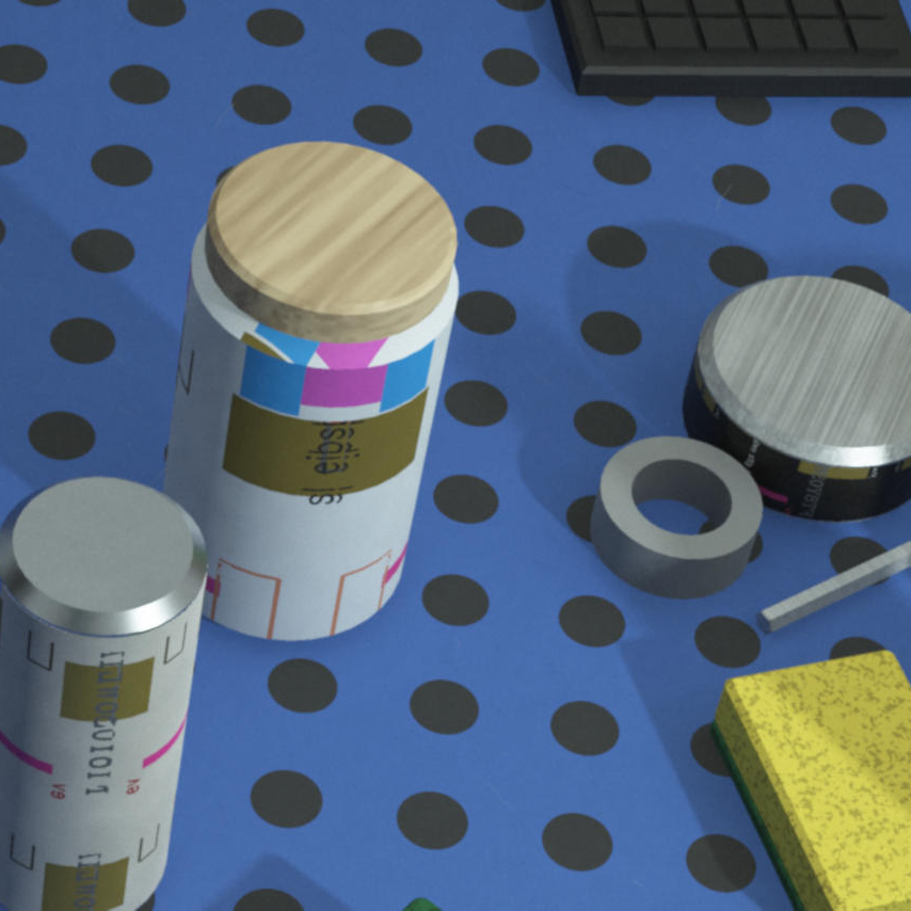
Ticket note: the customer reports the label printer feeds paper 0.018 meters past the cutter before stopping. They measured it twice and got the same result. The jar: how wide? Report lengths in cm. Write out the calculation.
Distance: about 95.9 cm
Edge pixels: (179, 365), (432, 416)
Apparent span = sqrt((432 - 179)^2 + (416 - 365)^2) = 258 px
Focal length: about 3390 px
True span = distance * apparent span / focal length = 95.9 * 258 / 3390 = 7.3 cm
